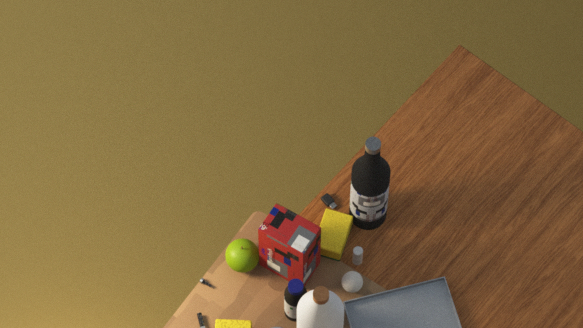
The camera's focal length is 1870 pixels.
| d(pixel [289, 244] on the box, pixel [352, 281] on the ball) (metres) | 0.18 |
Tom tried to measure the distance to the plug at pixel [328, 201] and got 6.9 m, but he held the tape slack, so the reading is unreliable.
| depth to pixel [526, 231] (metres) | 3.79 |
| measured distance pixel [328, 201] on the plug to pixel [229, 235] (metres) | 0.71 |
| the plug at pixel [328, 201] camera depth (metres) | 3.81 |
